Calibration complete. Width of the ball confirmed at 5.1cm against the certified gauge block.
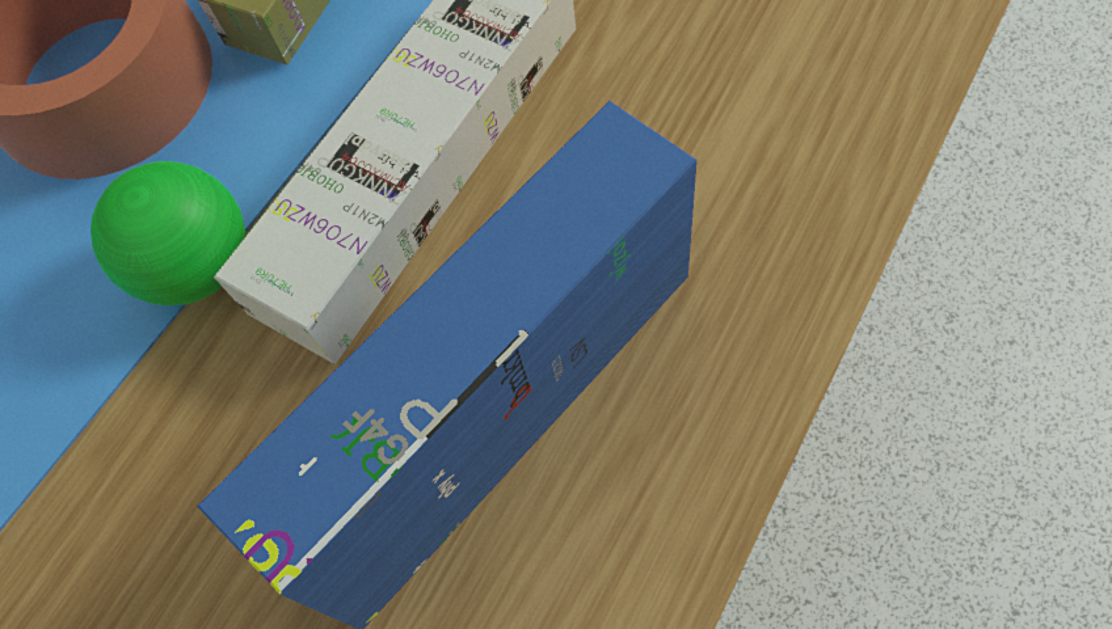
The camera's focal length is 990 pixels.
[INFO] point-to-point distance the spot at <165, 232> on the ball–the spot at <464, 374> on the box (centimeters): 14.7
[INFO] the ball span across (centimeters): 5.1
